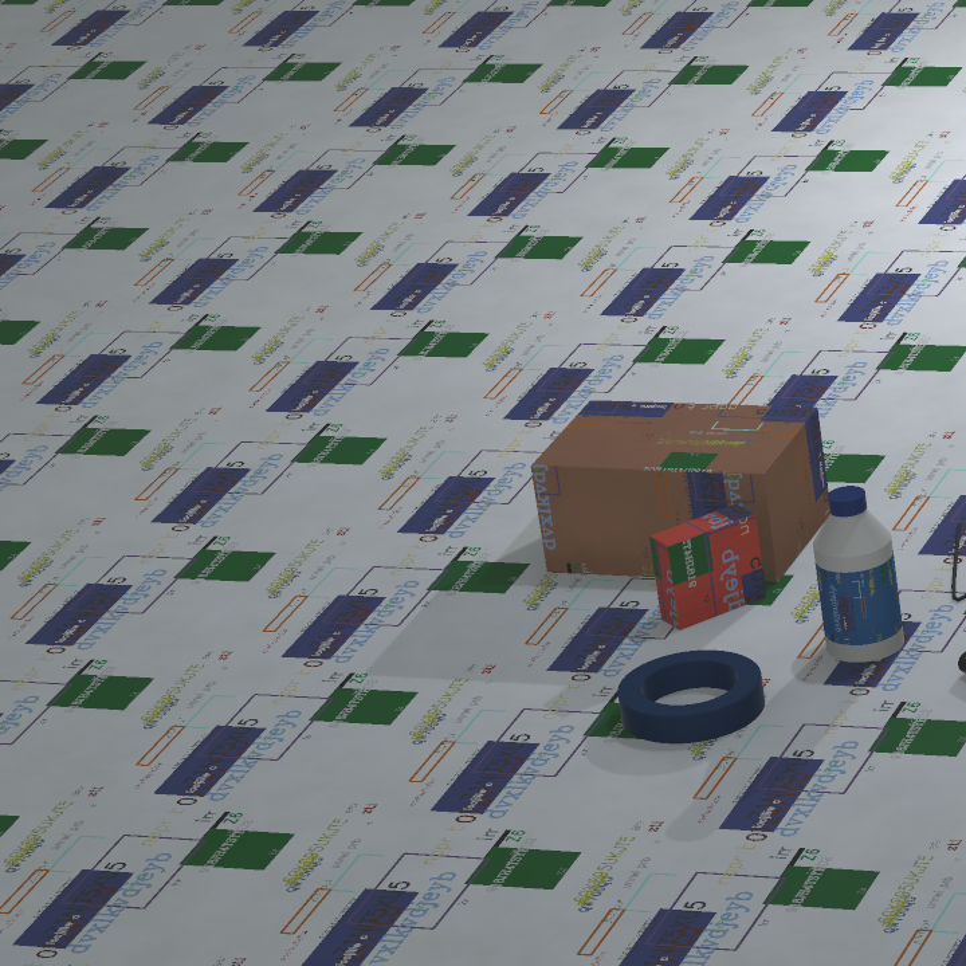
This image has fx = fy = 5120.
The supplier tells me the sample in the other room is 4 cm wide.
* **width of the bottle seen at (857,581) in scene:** 6 cm.
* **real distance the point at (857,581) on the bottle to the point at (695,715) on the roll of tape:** 18 cm.
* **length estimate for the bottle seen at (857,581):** 14 cm.
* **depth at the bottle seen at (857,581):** 400 cm.
